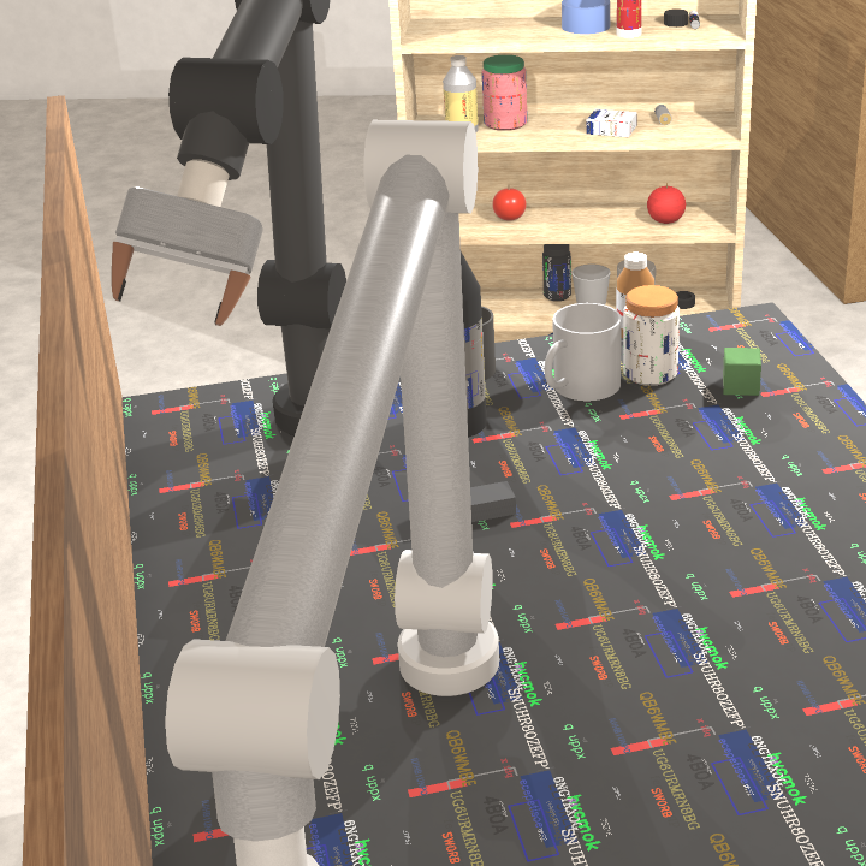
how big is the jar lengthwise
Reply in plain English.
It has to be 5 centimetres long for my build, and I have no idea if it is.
I'd put the jar at 13 centimetres.
